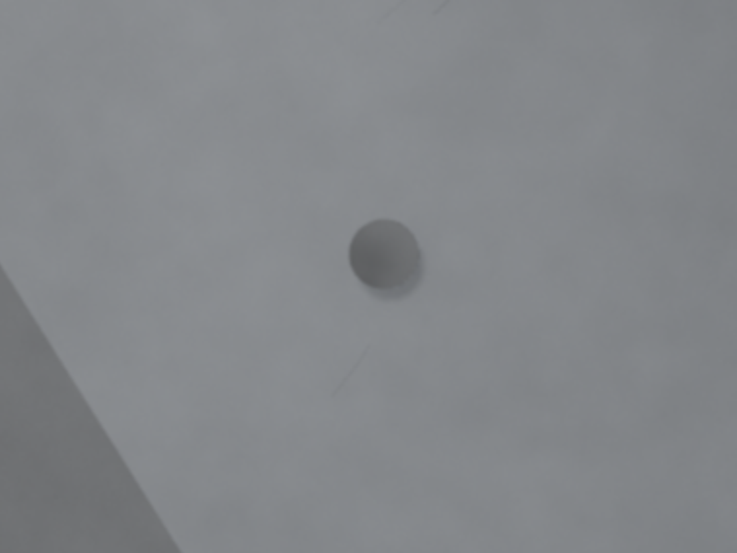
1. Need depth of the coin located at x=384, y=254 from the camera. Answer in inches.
8.9
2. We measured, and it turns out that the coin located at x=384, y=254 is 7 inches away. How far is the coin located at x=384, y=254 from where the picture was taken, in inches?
7
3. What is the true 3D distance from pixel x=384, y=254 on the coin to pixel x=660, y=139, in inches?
3.1
